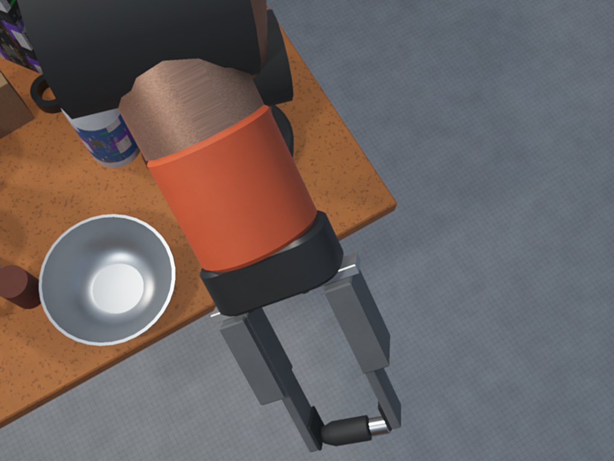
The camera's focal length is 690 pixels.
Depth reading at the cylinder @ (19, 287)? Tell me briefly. 0.749 meters from the camera.
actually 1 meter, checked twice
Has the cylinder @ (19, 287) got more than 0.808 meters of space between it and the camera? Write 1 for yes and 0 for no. 1
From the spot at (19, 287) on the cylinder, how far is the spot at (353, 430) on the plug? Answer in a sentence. It comes to 0.635 meters.
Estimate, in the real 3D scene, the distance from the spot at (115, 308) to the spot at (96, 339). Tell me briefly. 0.069 meters
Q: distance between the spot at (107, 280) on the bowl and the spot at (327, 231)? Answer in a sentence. It comes to 0.668 meters.
